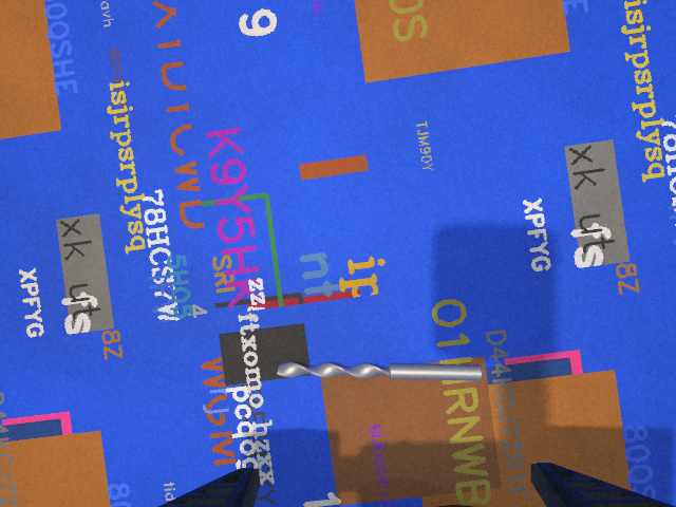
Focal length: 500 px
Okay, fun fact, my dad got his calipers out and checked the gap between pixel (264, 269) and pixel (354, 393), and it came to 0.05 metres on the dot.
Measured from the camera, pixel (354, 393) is 0.165 metres away.
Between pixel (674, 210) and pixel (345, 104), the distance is 0.109 metres.
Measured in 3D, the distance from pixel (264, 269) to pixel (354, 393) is 0.05 metres.
